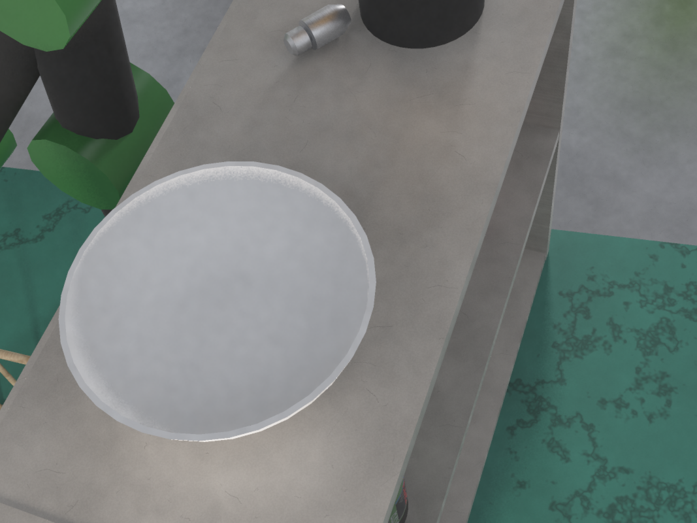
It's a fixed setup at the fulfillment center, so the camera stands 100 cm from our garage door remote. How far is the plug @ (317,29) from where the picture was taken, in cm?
Around 56.5 cm.
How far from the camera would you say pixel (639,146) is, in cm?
Around 192.5 cm.
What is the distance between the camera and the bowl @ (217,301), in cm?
Around 48.8 cm.
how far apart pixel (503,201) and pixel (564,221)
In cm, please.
Around 116.9 cm.
